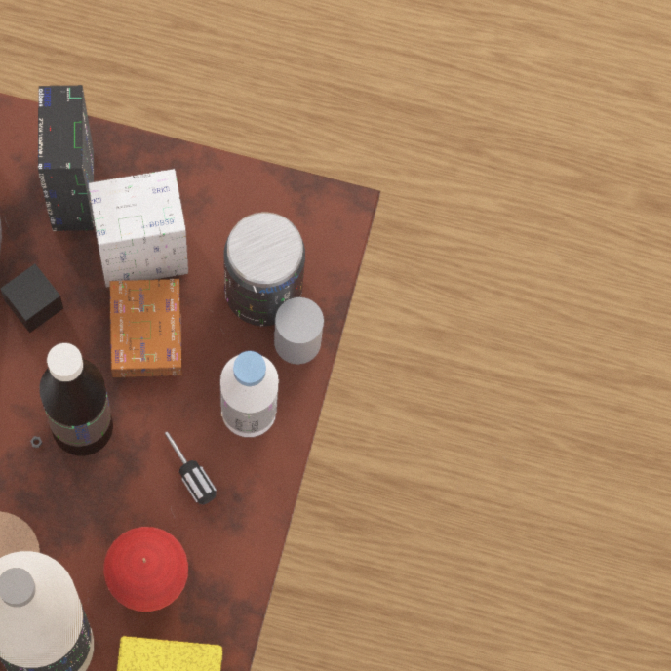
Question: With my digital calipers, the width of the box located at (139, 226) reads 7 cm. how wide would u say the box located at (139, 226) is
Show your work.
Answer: Physical size = 7.0 cm (as stated)
Answer: 7.0 cm
